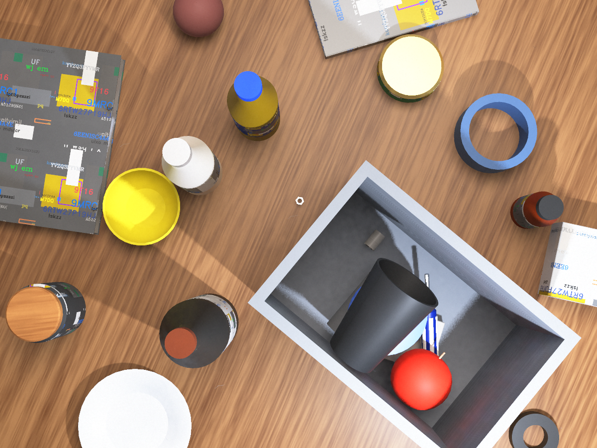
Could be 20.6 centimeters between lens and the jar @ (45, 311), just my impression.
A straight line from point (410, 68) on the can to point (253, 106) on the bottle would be 25.5 centimeters long.
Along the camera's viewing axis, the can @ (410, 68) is 116.6 centimeters out.
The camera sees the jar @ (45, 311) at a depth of 106.5 centimeters.
